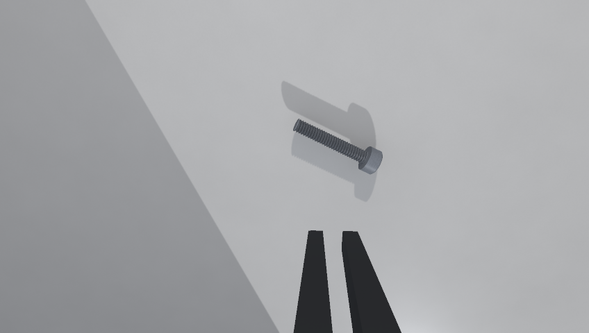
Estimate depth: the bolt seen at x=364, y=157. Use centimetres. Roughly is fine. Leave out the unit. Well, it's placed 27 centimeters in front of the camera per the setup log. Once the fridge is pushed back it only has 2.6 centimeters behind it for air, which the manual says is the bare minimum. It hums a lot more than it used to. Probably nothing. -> 27
